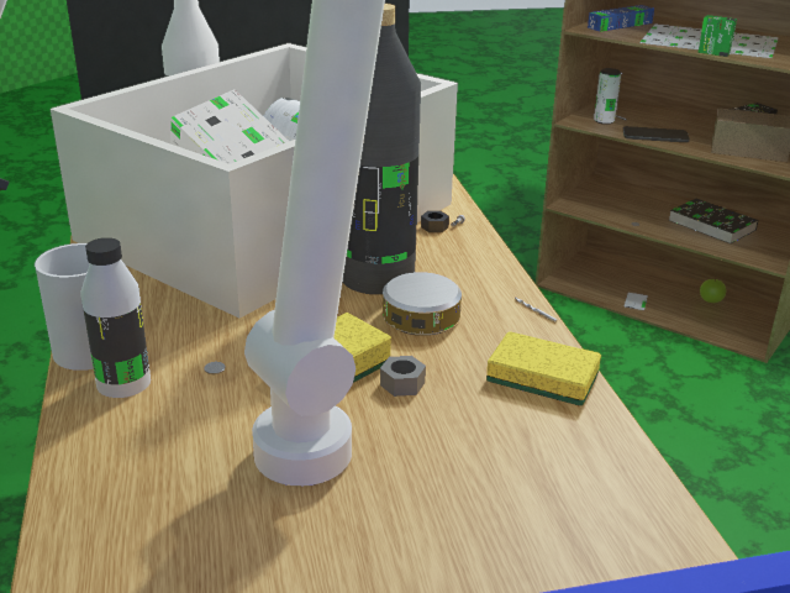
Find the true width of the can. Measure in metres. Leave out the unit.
0.082
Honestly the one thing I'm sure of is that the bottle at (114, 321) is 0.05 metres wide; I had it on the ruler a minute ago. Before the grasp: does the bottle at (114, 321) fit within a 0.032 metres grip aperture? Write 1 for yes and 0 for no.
0
